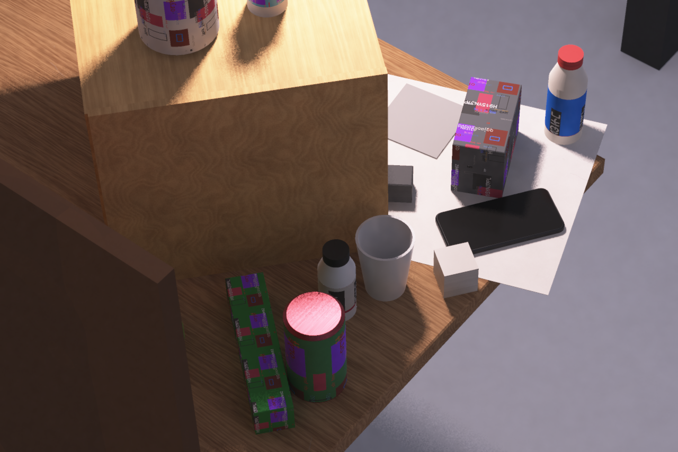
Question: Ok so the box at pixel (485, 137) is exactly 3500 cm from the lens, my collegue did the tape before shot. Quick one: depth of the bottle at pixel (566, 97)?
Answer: about 221 cm

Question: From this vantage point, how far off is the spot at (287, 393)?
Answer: about 199 cm

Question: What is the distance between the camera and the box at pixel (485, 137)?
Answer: That 3500 cm doesn't fit this picture. I'd estimate 217 cm.

